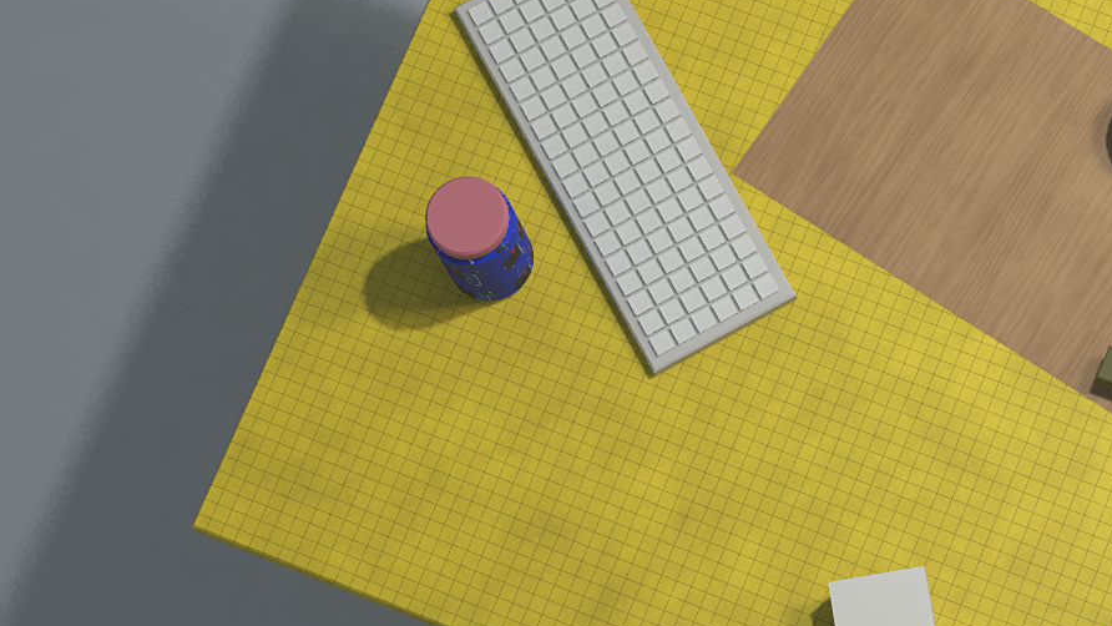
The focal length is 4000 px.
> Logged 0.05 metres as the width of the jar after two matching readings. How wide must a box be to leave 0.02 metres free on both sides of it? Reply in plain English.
That would be 0.09 metres.
